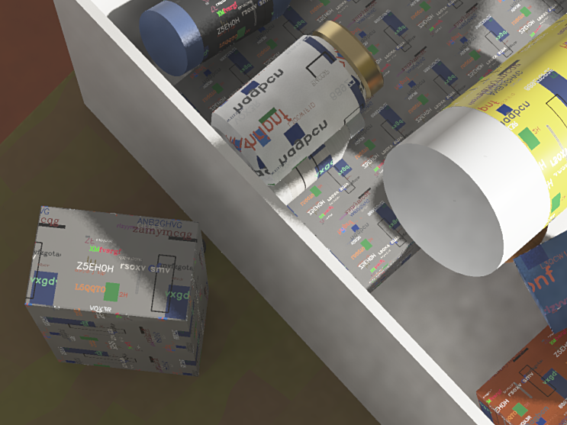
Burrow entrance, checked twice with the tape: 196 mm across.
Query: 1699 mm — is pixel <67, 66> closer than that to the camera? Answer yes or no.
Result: No.
